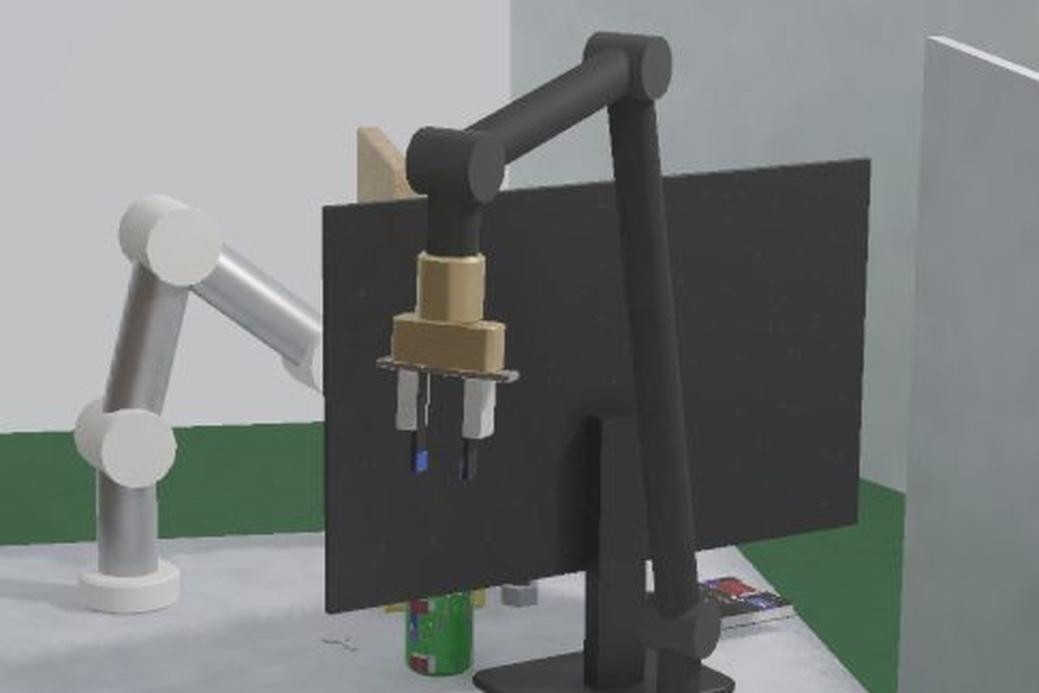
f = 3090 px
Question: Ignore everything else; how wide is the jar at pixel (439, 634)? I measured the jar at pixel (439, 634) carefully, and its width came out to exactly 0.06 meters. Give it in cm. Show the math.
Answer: Physical size ≈ 6.0 cm (your figure)
So the width is 6.0 cm.
